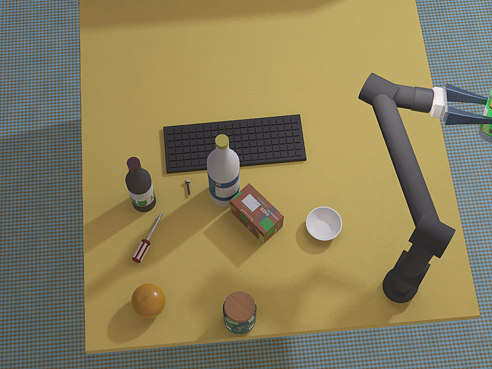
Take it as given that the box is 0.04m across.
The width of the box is 0.04m.
